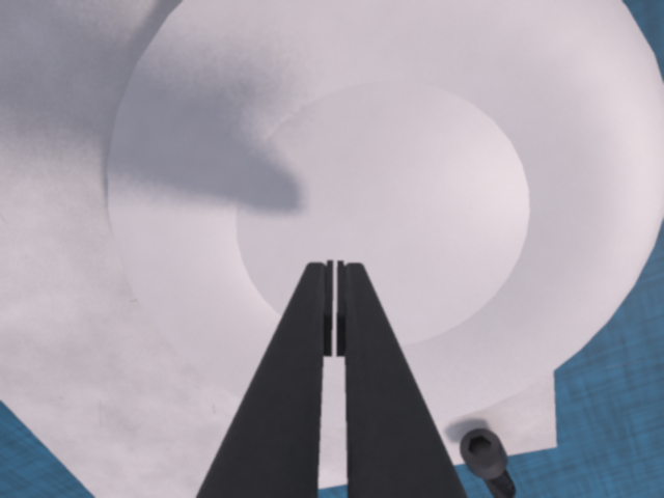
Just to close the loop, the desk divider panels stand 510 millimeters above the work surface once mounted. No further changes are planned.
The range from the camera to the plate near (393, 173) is 162 millimeters.
